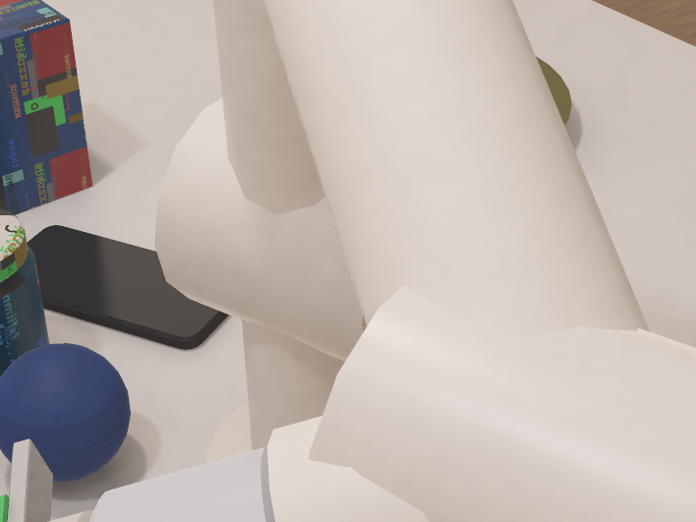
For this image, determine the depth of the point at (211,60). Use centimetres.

110.5

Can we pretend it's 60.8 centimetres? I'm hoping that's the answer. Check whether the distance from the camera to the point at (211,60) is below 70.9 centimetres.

Nope.

